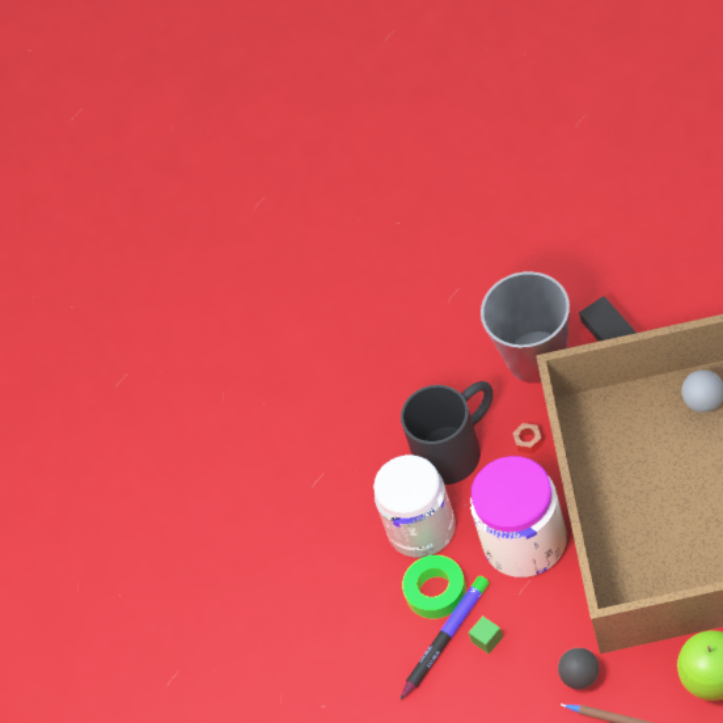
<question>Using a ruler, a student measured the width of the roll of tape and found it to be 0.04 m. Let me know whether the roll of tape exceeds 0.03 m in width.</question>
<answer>Yes</answer>
